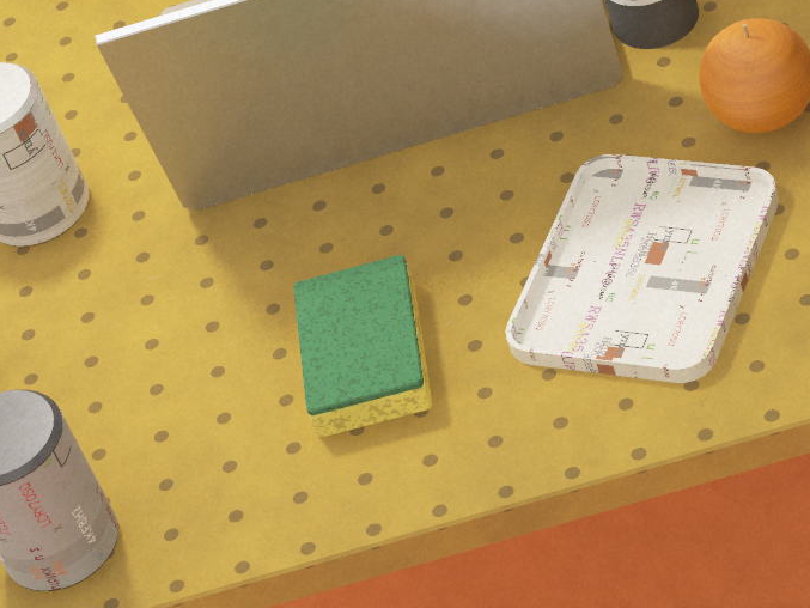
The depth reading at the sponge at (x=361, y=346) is 6.1ft.
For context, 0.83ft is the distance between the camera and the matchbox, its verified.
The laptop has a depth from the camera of 6.3ft.
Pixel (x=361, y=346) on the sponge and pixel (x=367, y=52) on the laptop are 0.6ft apart.
